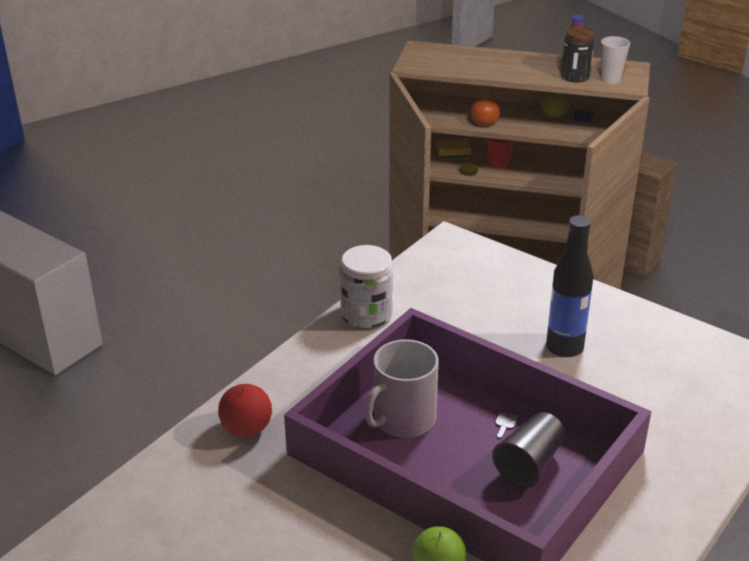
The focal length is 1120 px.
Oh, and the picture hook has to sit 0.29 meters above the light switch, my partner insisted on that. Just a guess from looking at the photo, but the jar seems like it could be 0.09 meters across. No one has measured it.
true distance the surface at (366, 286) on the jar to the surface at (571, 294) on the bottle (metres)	0.31
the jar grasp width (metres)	0.08
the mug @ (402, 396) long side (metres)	0.14
